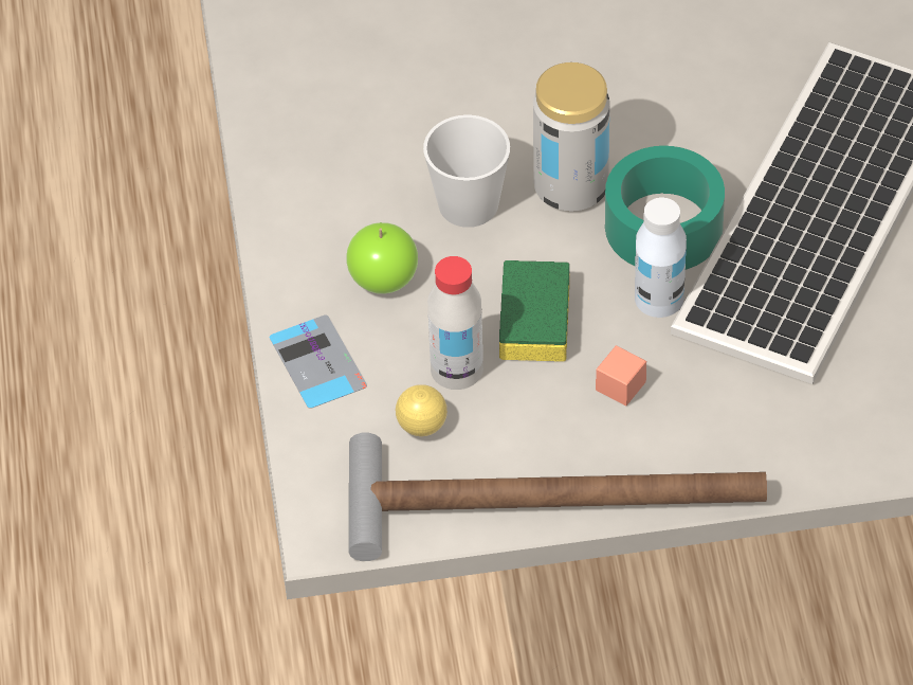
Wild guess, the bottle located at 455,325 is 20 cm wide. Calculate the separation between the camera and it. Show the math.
True size ≈ 4.3 cm
Edges: (428, 324), (481, 321)
Size in pixels = √((481 - 428)² + (324 - 321)²) = 53 px
Focal length ≈ 3750 px
Depth = focal length · true size / size in pixels = 3750 · 4.3 / 53 = 304.2 cm
